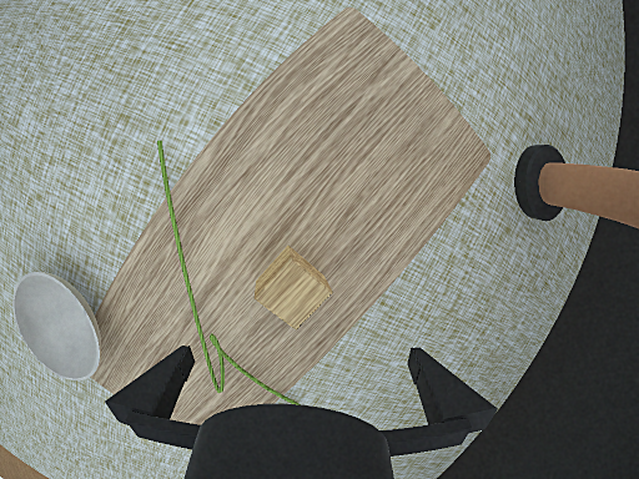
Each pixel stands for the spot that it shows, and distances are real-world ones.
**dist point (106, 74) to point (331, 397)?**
roughly 40.3cm

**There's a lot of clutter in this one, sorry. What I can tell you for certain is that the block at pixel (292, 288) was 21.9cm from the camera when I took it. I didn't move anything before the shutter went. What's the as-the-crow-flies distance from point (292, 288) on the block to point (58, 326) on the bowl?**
roughly 27.2cm

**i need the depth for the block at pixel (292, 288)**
21.9cm

